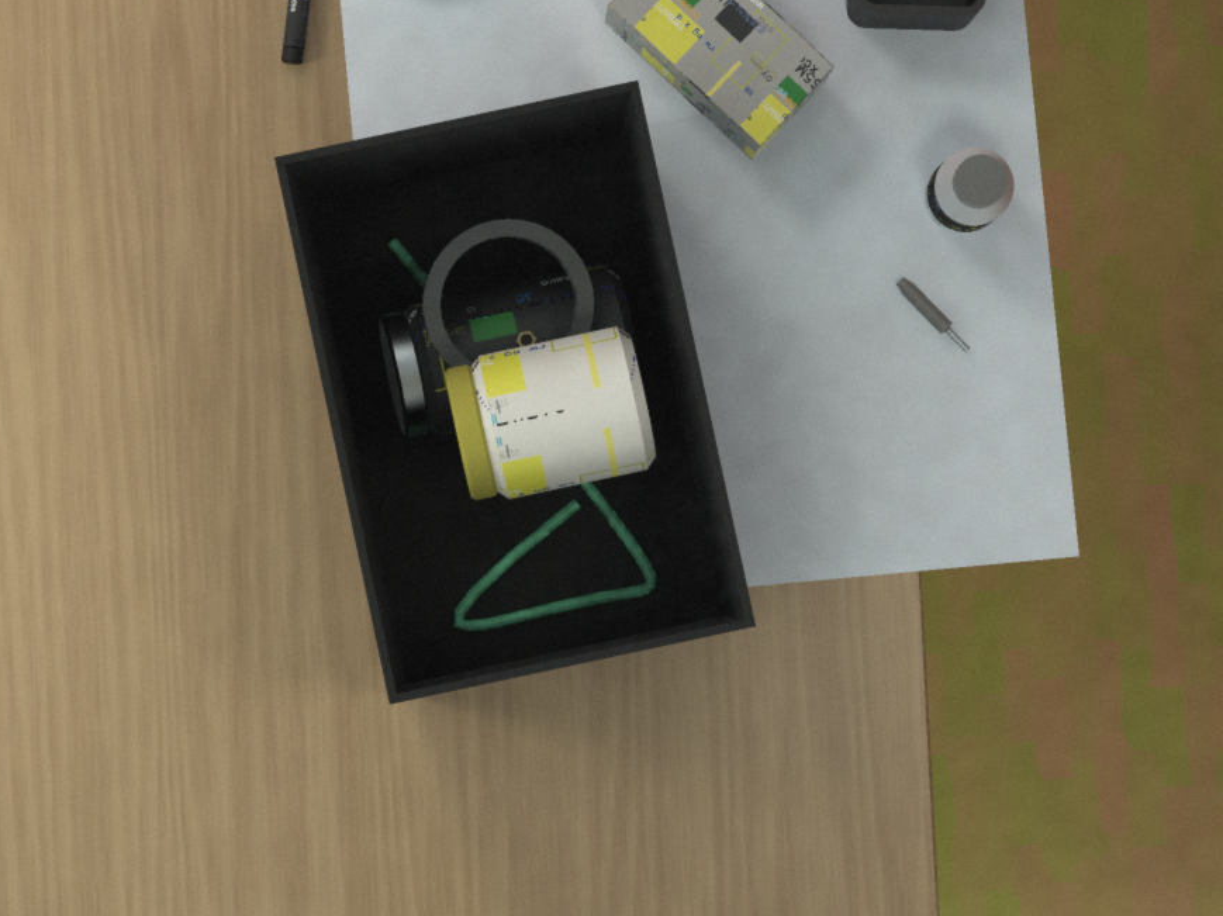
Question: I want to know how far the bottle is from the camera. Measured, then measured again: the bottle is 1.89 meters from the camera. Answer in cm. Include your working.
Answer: Distance from the camera = 189.0 cm (as stated)
There's nothing to calculate: the depth is 189.0 cm.
